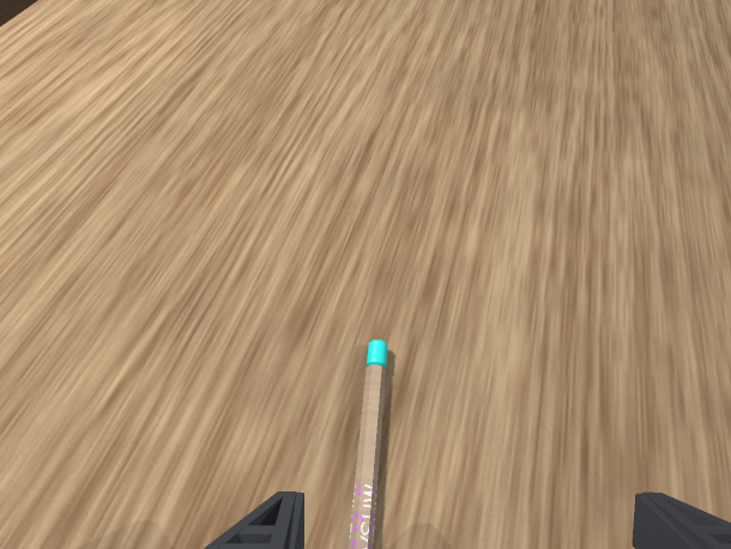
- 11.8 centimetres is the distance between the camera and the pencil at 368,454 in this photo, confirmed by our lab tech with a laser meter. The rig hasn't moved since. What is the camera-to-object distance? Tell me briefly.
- 11.8 centimetres from the camera.
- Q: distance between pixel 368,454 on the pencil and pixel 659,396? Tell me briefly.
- Straight line: 8.6 centimetres.
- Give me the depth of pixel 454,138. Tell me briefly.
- 19.5 centimetres.
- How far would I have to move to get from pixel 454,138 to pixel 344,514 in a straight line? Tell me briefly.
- 14.3 centimetres
